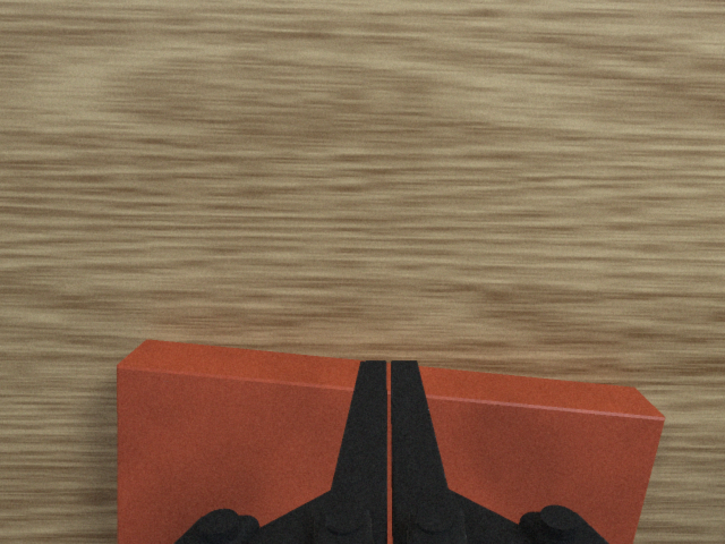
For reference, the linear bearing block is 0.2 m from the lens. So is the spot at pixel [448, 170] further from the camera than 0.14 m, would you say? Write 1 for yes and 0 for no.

1

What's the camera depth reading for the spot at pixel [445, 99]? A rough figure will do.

~0.18 m

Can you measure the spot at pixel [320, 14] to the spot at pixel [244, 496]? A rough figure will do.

~0.16 m

